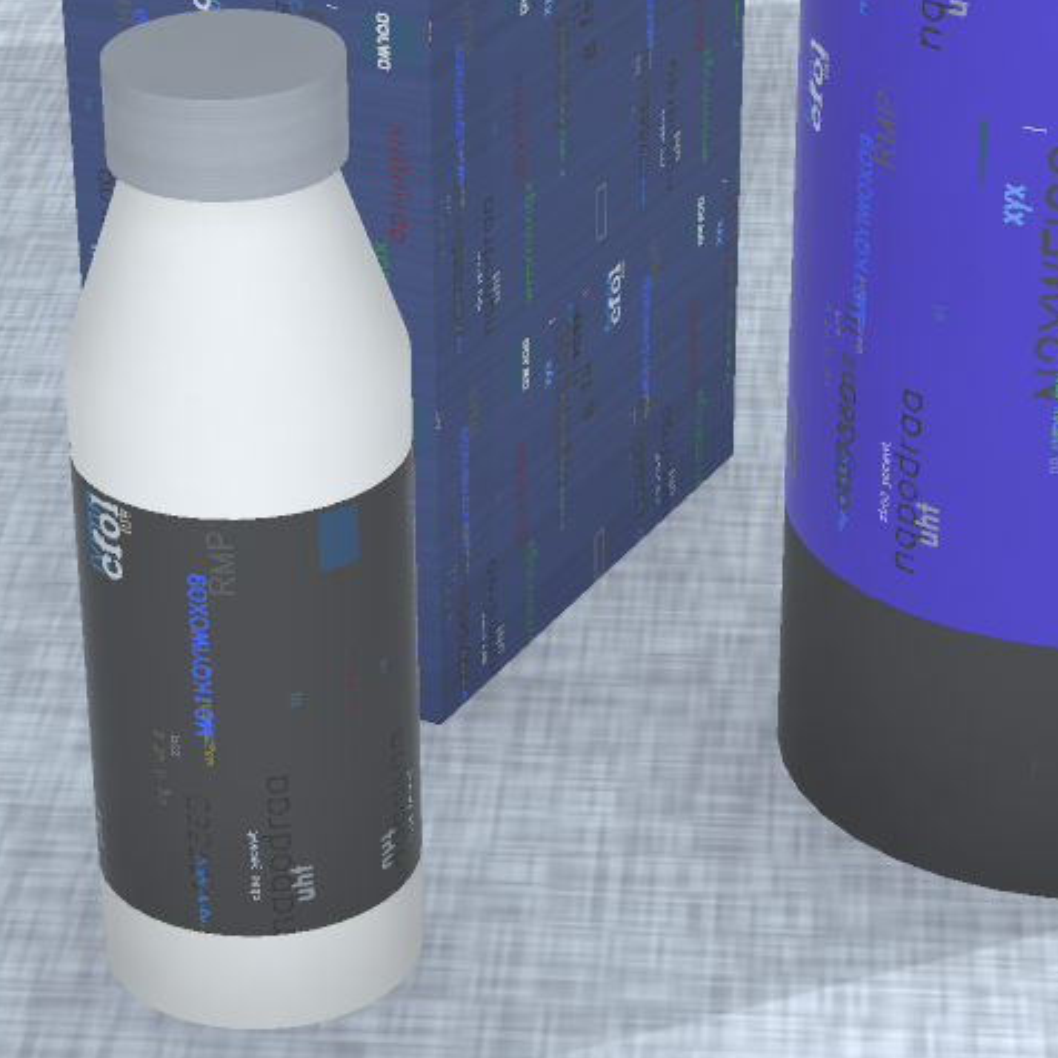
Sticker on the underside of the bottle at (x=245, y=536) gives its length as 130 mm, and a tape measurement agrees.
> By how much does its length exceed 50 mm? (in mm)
80 mm
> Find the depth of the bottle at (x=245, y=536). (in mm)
483 mm
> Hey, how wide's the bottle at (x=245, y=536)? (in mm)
42 mm
